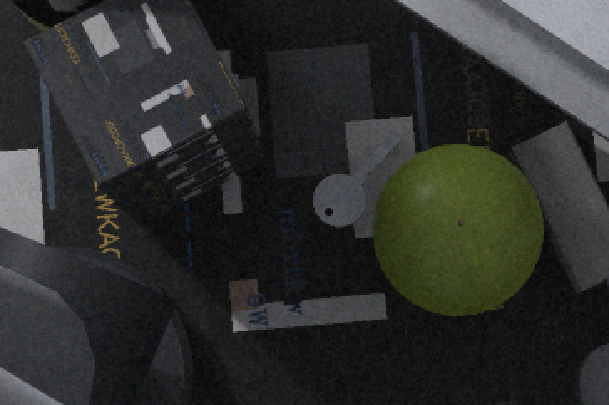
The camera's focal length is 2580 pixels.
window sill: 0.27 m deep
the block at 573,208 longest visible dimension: 0.07 m
